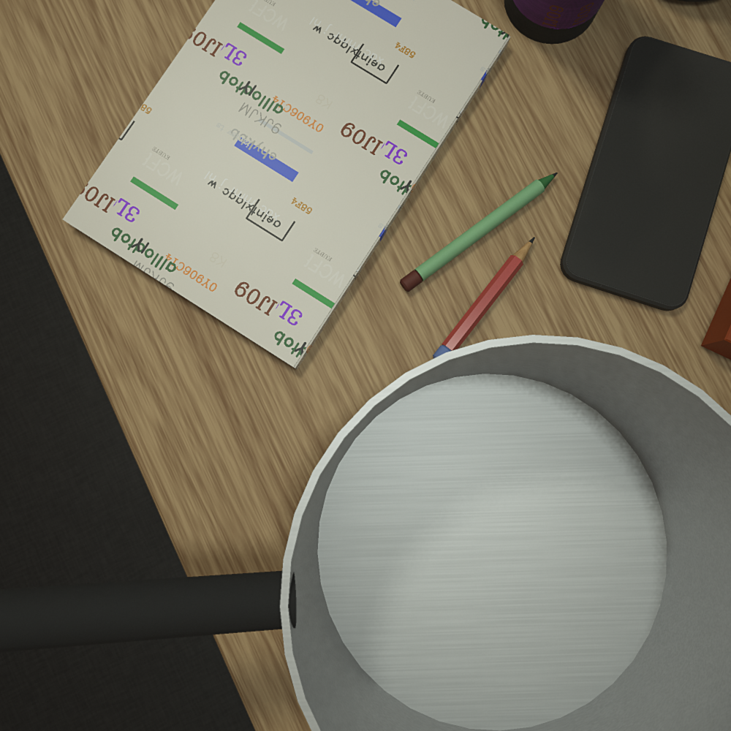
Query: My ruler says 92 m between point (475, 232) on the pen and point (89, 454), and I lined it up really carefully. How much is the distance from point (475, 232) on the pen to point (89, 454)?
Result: About 91.6 centimeters, going by the photo. Is 92 m a typo?
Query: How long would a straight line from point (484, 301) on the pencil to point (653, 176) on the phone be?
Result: Looks like 11.9 centimeters.
